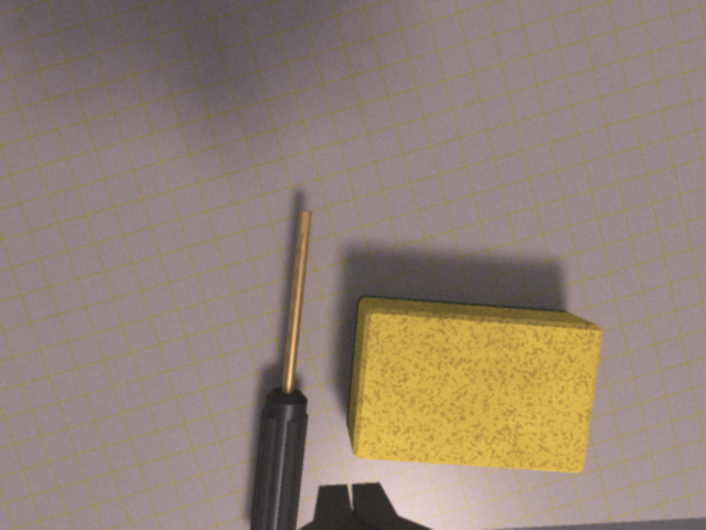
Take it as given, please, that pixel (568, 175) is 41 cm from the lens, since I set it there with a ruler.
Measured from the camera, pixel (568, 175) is 41 cm away.
